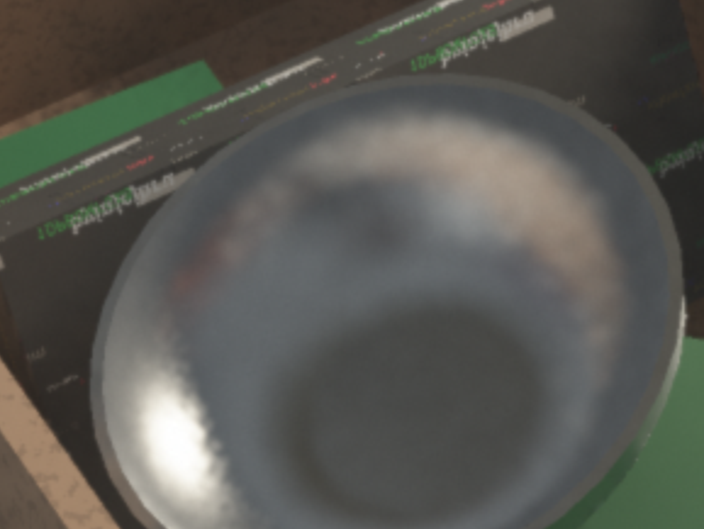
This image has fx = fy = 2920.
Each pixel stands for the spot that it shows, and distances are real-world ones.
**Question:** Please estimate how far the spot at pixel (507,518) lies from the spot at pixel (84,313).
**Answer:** 114mm

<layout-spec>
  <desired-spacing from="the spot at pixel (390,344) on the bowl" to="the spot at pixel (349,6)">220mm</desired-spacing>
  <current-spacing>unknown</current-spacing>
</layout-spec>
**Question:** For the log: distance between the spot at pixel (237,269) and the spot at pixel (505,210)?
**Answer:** 64mm

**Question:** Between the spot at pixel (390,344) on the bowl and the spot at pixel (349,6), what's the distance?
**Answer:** 201mm

